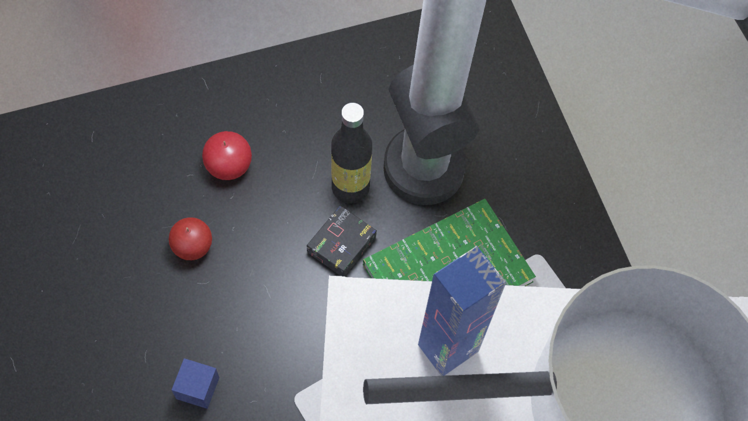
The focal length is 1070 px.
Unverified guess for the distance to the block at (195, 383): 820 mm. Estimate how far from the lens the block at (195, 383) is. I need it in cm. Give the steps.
Actual span ≈ 5.6 cm
Endpoints: (176, 377), (214, 389)
Apparent span = √((214 - 176)² + (389 - 377)²) = 40 px
Depth = focal length · actual span / apparent span = 1070 · 5.6 / 40 = 149.8 cm
